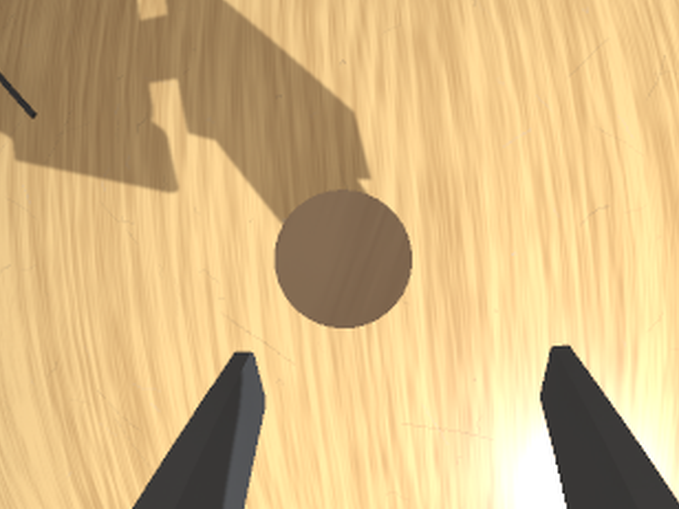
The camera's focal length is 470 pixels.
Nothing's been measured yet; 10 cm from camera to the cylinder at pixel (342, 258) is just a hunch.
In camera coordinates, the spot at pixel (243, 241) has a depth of 18 cm.
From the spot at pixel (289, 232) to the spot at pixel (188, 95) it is 11 cm.
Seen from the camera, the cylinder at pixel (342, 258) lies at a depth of 11 cm.
